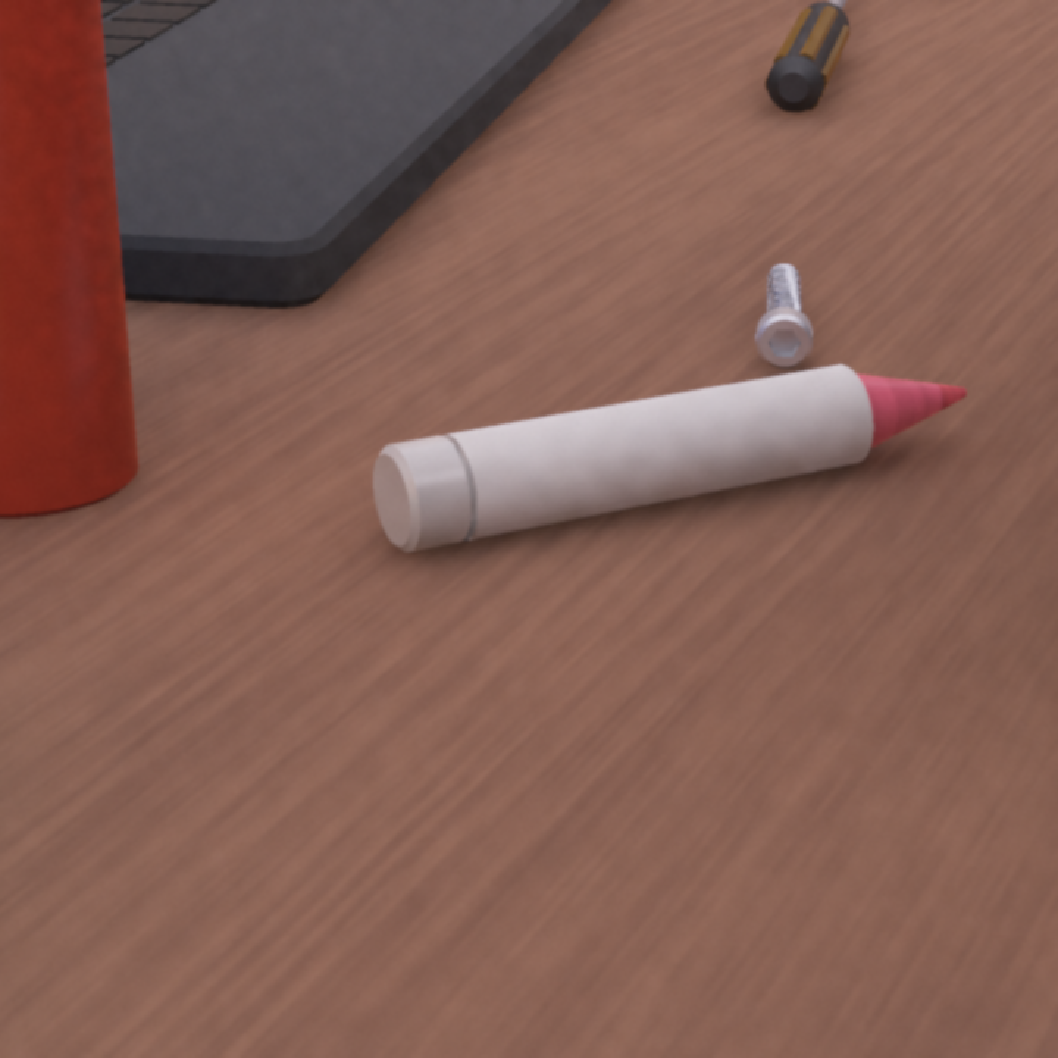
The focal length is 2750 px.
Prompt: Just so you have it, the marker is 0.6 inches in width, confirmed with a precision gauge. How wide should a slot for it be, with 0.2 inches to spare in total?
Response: 0.8 inches.

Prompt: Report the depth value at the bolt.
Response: Approximately 18.8 inches.

